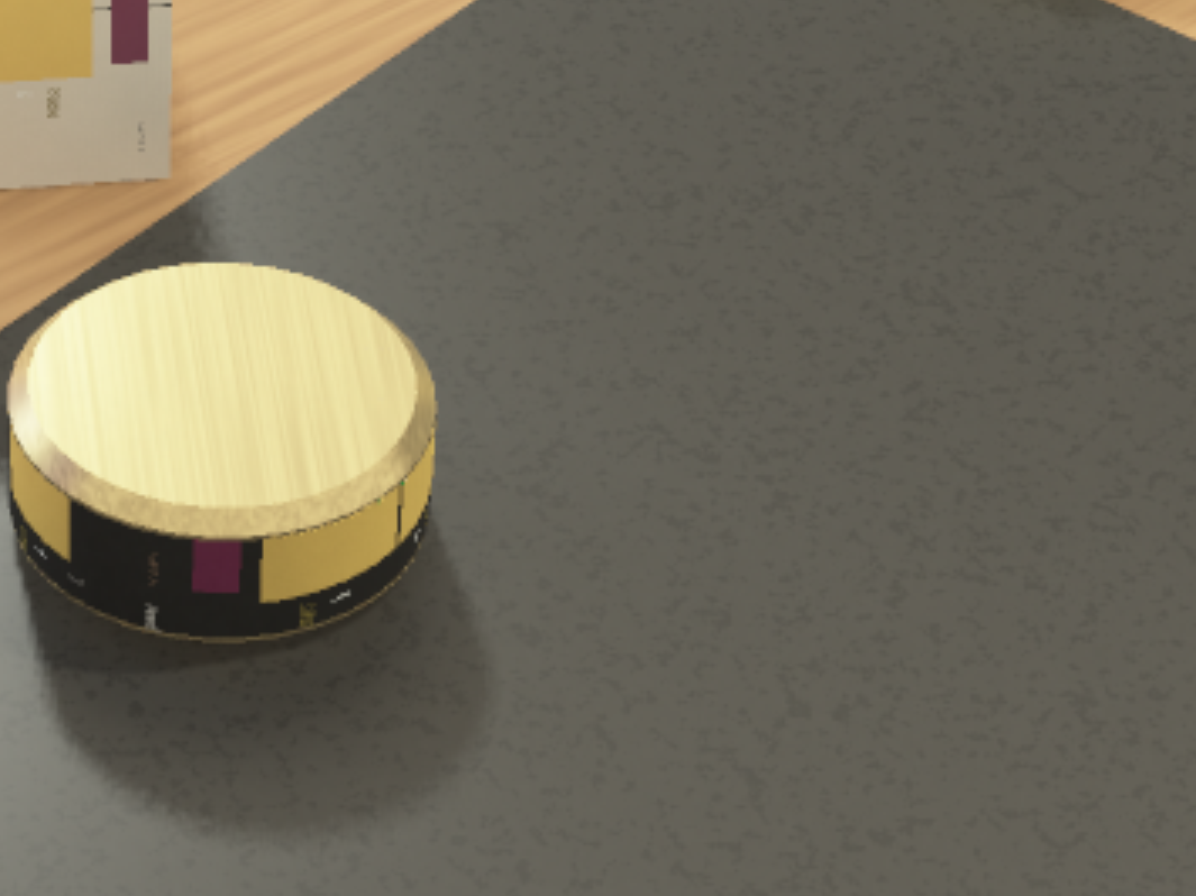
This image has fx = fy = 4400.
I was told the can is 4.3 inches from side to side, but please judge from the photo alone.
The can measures 3.3 inches across.
